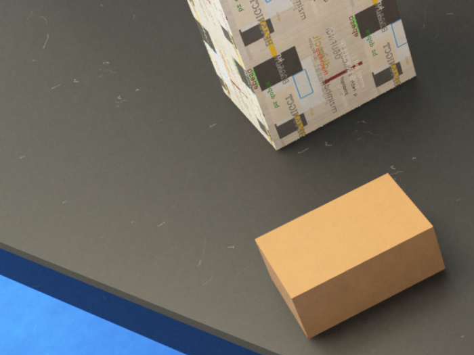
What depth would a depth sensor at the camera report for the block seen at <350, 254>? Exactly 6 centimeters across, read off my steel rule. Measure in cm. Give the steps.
Actual size = 6.0 cm, as given
Edges: (279, 290), (425, 217)
Size in pixels = √((425 - 279)² + (290 - 217)²) = 163 px
Focal length ≈ 1170 px
Depth = focal length · actual size / size in pixels = 1170 · 6.0 / 163 = 43.1 cm
